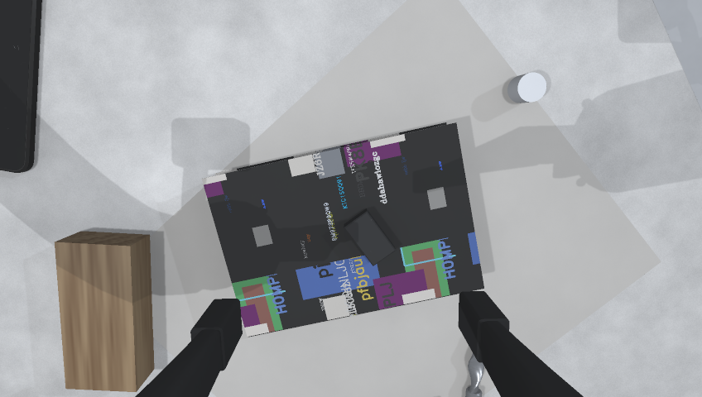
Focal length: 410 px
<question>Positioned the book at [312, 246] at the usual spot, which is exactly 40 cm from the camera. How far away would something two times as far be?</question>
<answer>80 cm</answer>
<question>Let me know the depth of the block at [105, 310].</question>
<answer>Approximately 41 cm</answer>
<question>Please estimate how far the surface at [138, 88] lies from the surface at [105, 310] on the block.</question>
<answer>Approximately 22 cm</answer>
